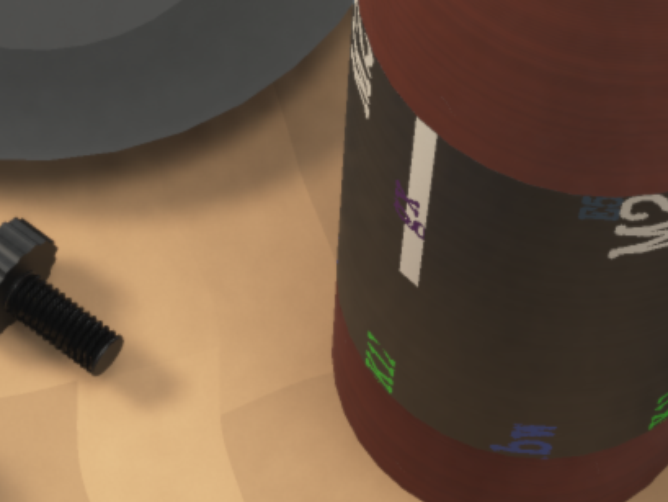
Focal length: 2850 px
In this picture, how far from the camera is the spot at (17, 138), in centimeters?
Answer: 57.2 centimetres
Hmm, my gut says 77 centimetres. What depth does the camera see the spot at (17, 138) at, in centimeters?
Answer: 57.2 centimetres
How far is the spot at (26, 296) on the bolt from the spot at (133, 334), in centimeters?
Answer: 2.6 centimetres
